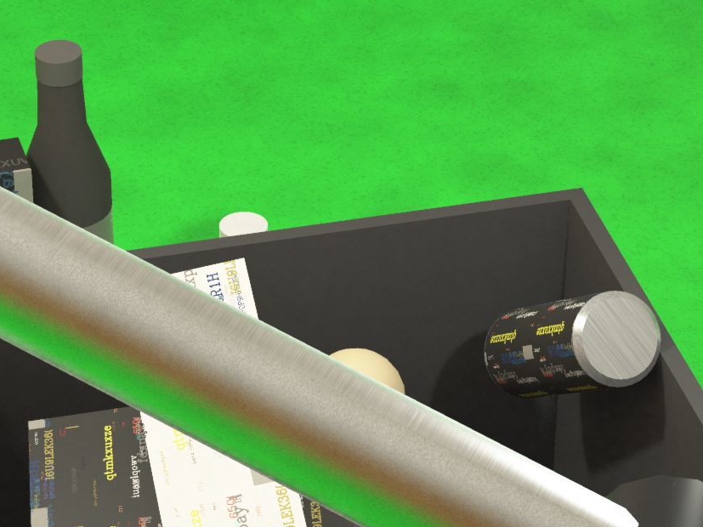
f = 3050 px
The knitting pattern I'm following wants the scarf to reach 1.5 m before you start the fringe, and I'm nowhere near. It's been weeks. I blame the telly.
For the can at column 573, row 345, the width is 0.05 m.
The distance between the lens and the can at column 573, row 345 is 1.67 m.
